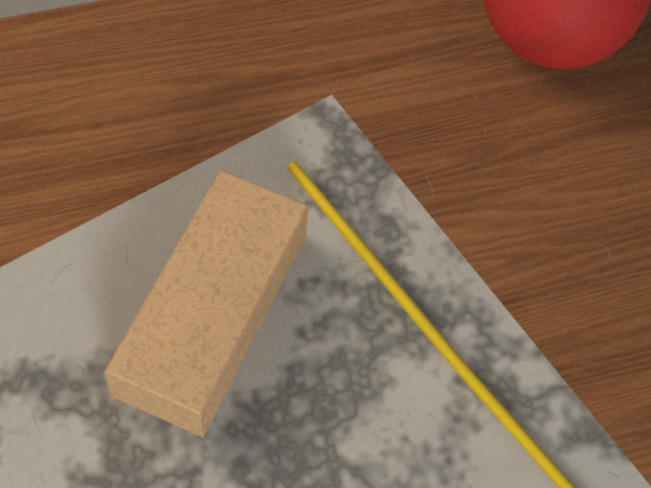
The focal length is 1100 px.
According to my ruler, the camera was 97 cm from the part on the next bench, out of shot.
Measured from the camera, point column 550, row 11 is 51 cm away.
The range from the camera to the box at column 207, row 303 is 45.7 cm.
